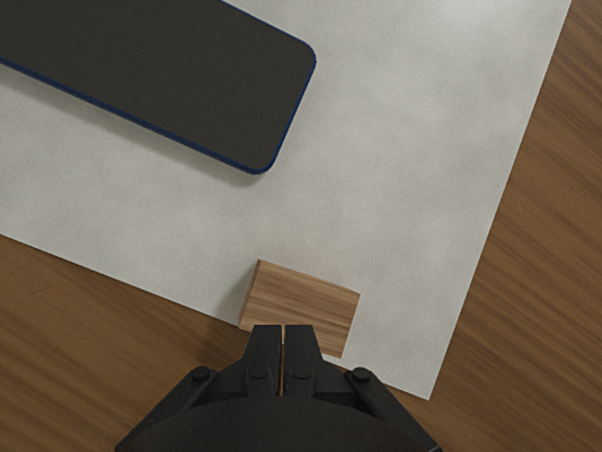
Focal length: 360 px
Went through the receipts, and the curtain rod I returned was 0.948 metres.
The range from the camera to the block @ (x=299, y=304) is 0.161 metres.
